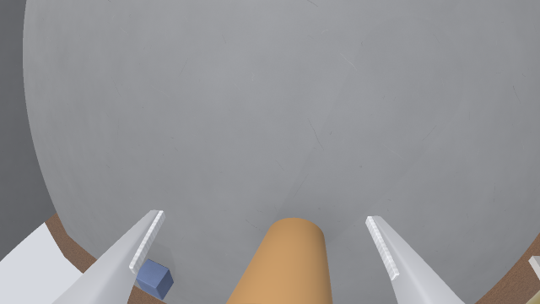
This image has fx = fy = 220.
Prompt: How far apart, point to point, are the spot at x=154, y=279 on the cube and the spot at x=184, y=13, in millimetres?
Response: 336

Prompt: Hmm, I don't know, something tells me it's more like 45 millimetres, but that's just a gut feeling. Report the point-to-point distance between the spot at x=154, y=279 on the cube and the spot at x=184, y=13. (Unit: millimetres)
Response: 336

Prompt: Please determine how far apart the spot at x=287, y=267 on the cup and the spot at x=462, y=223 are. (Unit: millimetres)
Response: 183

